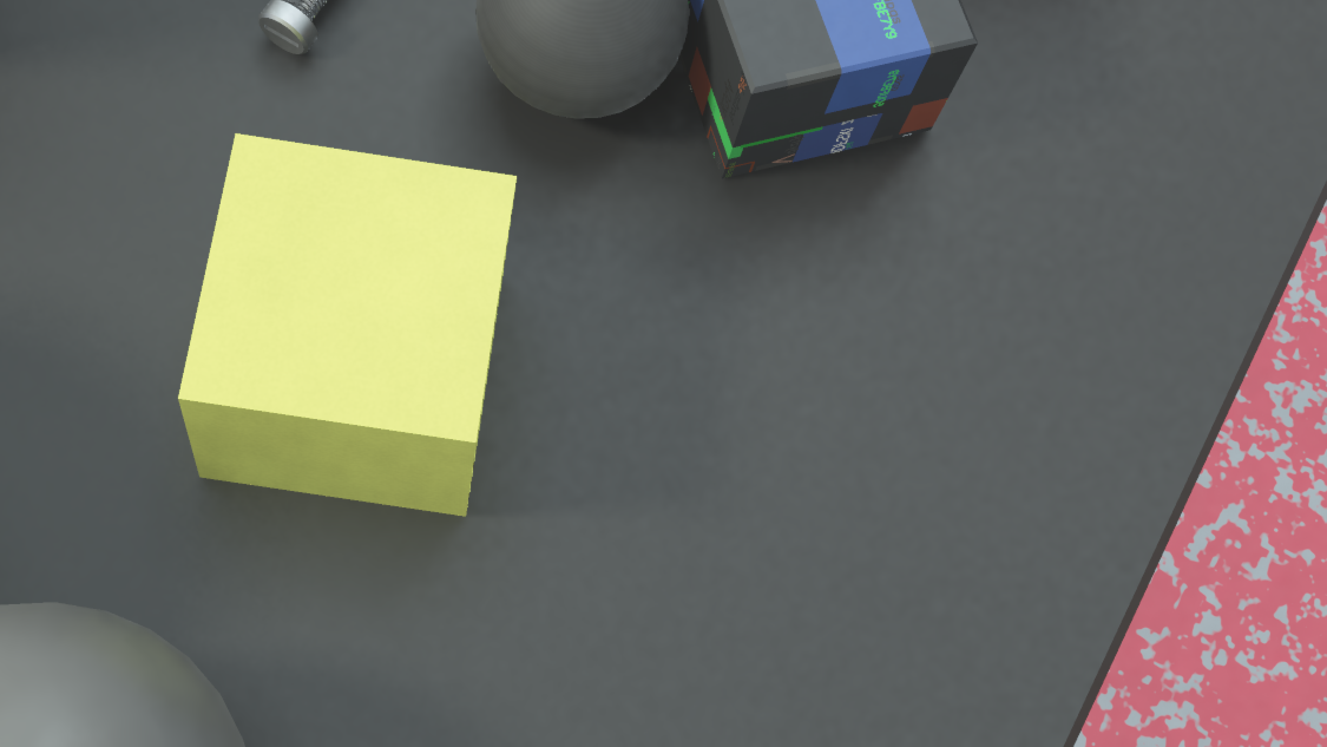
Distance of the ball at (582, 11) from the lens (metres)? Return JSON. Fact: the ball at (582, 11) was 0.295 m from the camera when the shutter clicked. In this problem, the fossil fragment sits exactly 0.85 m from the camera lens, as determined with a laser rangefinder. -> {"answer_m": 0.295}
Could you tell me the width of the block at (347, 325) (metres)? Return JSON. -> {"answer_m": 0.038}
